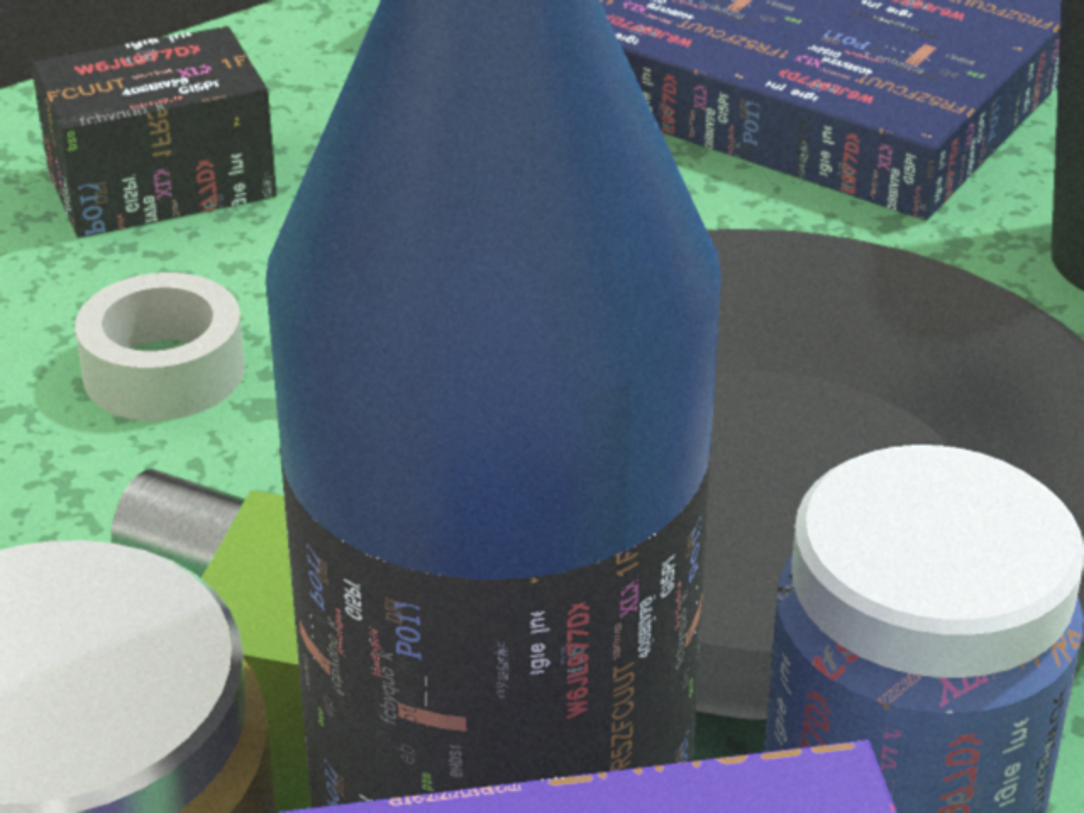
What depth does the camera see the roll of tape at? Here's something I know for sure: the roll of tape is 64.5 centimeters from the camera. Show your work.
Depth ≈ 64.5 cm (from the question)
There's nothing to calculate: the depth is 64.5 cm.
